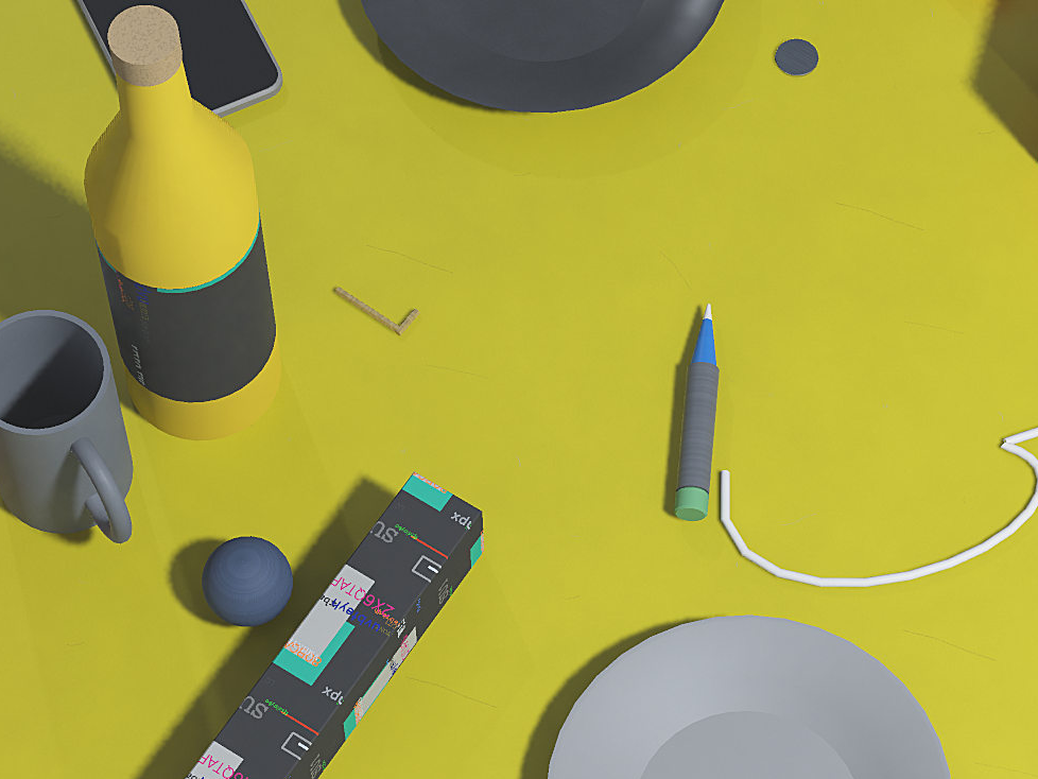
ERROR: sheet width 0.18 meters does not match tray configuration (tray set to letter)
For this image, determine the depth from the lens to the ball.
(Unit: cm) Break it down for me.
Actual size ≈ 4.2 cm
Edges: (215, 613), (278, 550)
Size in pixels = sqrt((278 - 215)^2 + (613 - 550)^2) = 89 px
Focal length ≈ 3900 px
Depth = focal length * actual size / size in pixels = 3900 * 4.2 / 89 = 184.0 cm
